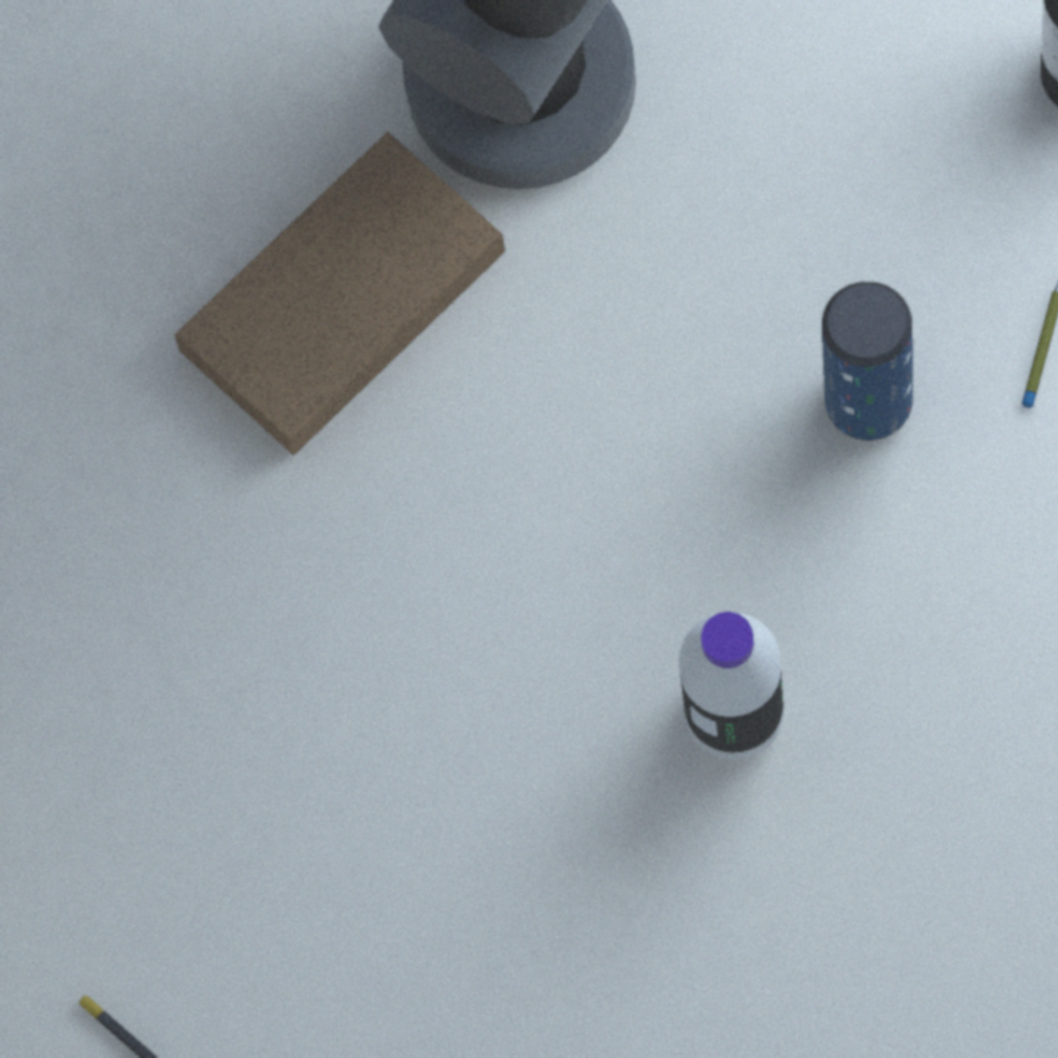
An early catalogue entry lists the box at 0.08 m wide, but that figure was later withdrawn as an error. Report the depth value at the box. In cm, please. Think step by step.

Real span: about 10.3 cm
Opposite edges: (282, 232), (399, 353)
Span in pixels = sqrt((399 - 282)^2 + (353 - 232)^2) = 168 px
Focal length: about 6390 px
Distance from the camera = focal length * real span / span in pixels = 6390 * 10.3 / 168 = 391.8 cm
